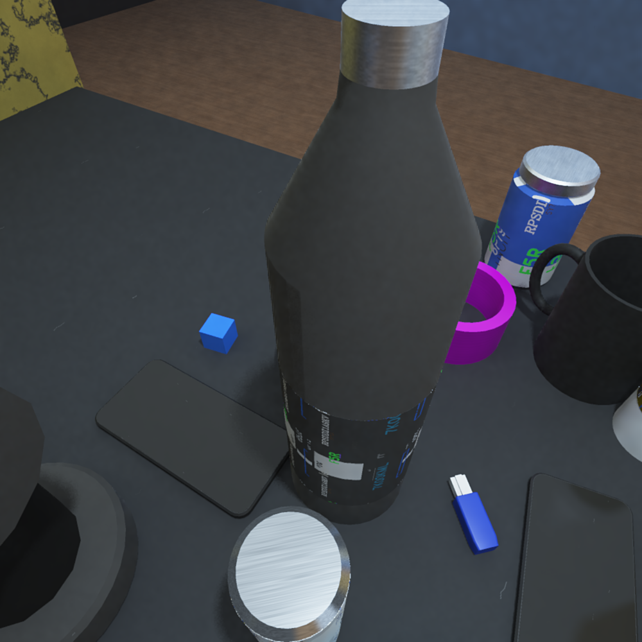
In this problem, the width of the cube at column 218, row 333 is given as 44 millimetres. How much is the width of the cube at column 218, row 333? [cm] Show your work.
Actual span ≈ 4.4 cm, as given
Answer: 4.4 cm
